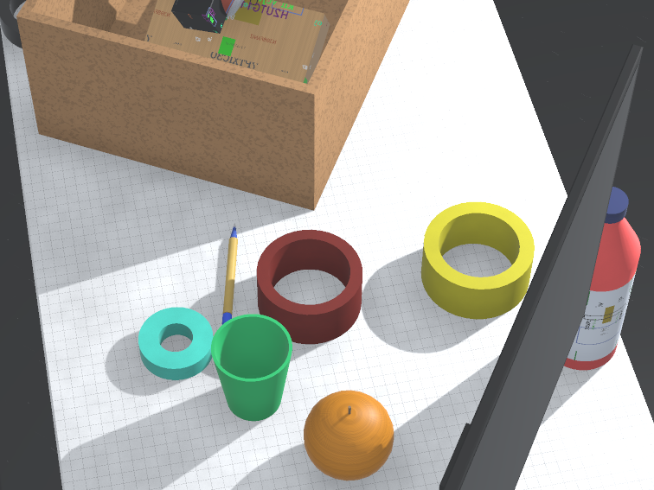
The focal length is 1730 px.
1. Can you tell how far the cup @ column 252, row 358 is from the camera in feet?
5.2 feet
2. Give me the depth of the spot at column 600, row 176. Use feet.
4 feet
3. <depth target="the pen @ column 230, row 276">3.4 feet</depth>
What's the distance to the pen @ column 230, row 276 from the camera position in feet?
3.4 feet
